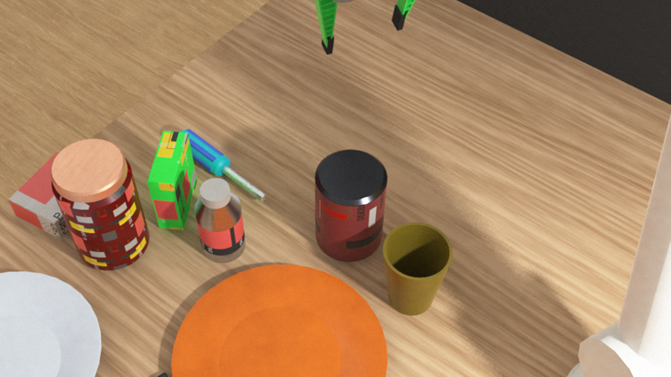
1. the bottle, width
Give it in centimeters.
4.7 cm
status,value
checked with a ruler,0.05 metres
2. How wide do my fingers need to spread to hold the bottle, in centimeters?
5 cm
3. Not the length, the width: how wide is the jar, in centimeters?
8.2 cm
